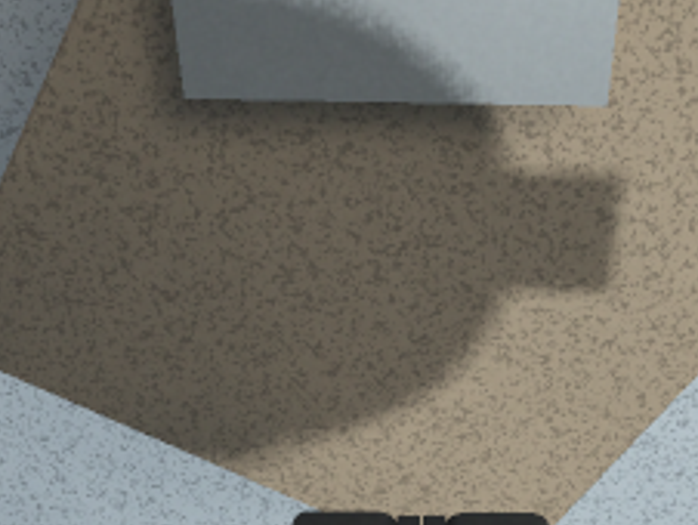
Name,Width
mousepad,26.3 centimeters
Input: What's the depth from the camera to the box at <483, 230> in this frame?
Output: The camera is 15.3 centimeters from the box at <483, 230>.
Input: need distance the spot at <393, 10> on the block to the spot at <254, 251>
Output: 5 centimeters
